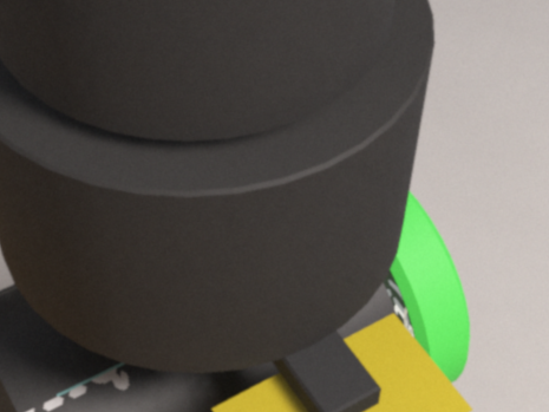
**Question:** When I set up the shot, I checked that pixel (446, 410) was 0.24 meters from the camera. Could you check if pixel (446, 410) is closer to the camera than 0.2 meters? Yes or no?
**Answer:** No

